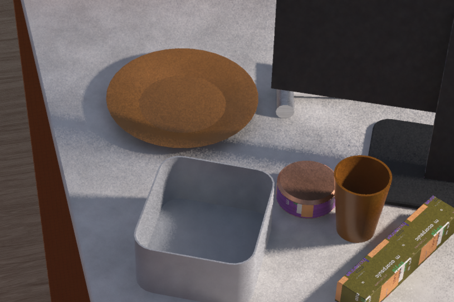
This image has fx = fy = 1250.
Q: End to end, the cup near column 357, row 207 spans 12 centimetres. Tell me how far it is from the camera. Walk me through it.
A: Real size ≈ 12.0 cm, as given
Endpoints: (362, 155), (362, 242)
Apparent size = 242 - 155 = 87 px
Distance = focal length * real size / apparent size = 1250 * 12.0 / 87 = 172.4 cm
